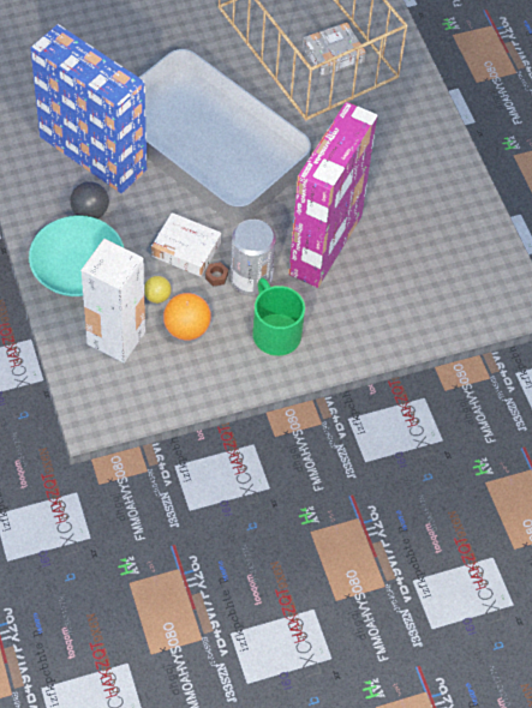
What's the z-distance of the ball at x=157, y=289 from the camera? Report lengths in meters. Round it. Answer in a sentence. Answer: The z-distance from the camera to the ball at x=157, y=289 is 2.7 m.
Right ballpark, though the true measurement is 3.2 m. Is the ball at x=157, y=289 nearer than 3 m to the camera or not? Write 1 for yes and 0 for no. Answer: 0
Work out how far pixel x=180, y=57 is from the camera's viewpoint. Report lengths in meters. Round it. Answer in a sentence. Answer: Pixel x=180, y=57 is at a depth of 3.5 m.
